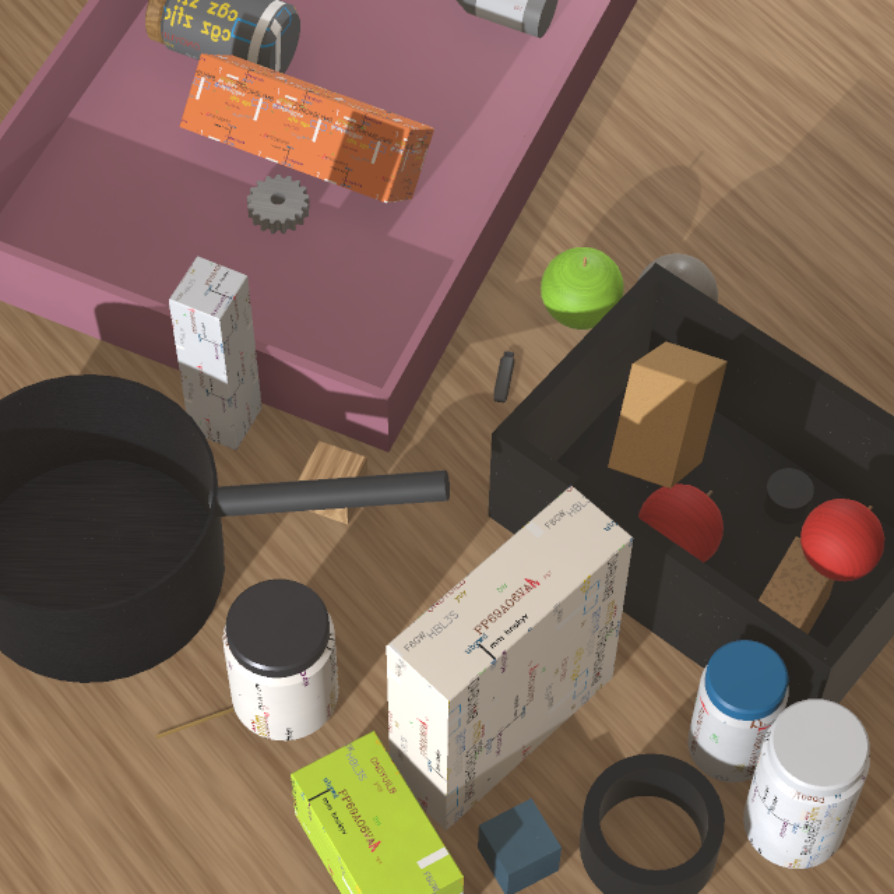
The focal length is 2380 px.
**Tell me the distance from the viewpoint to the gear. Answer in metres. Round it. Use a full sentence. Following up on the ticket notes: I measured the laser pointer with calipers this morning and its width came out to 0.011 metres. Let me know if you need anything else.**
Seen from the camera, the gear lies at a depth of 2 metres.

